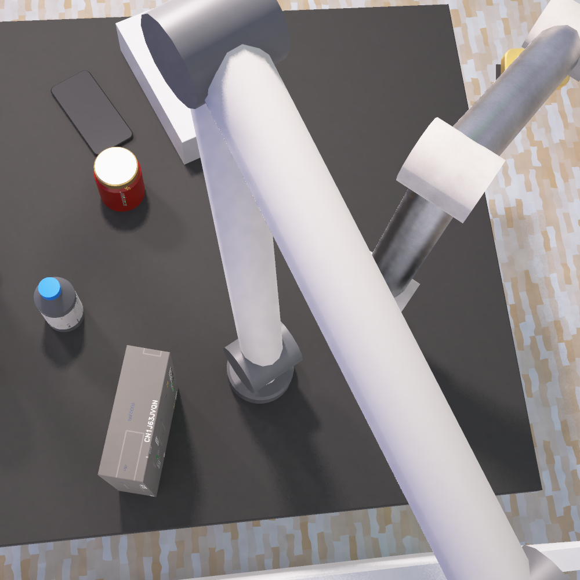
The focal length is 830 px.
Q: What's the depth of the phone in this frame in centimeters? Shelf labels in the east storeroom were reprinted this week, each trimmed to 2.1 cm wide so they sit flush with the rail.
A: I'd say 139.5 cm.
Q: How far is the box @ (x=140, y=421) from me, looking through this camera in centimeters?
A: Somewhere near 103 cm.
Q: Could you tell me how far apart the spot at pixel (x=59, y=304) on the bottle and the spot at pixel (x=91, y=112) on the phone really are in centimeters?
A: About 37.9 cm, straight-line.
